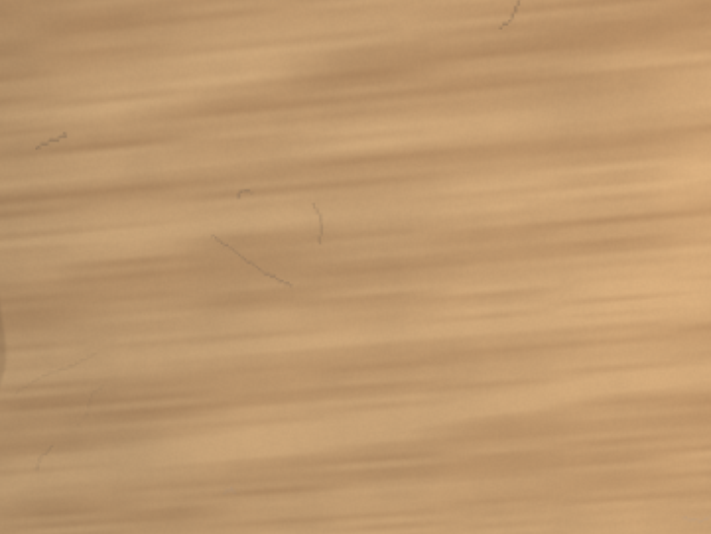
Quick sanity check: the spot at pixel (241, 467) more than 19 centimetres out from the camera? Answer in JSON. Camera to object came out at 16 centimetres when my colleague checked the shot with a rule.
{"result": false}
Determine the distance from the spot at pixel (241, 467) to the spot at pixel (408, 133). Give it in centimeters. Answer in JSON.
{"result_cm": 7}
